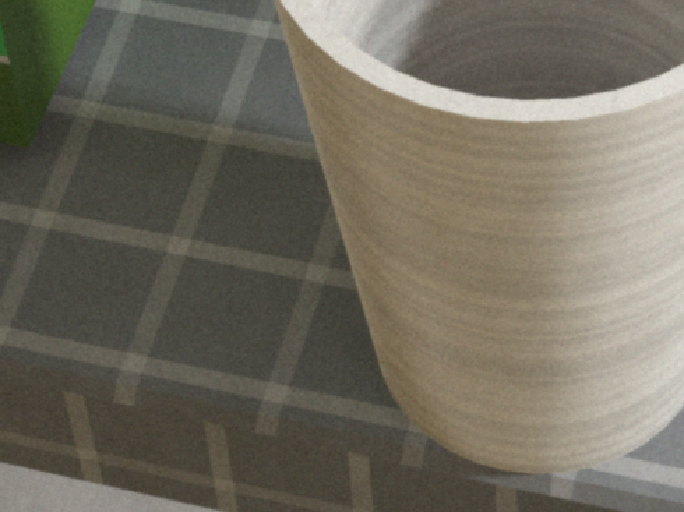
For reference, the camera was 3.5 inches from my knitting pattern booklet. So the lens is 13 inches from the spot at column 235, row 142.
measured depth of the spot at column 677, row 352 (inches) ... 12
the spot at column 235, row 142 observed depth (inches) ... 13
